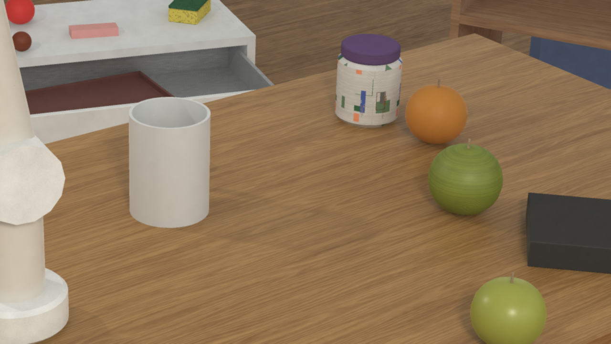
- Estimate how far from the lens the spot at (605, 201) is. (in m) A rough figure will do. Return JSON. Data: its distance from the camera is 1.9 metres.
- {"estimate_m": 1.9}
